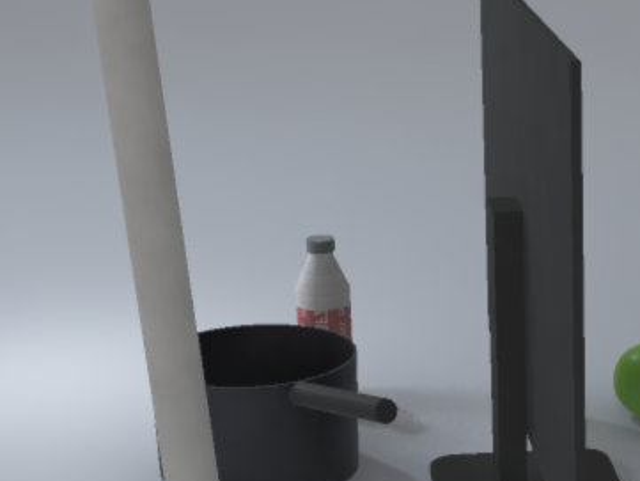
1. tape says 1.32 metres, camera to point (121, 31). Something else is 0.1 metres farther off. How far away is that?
1.42 metres
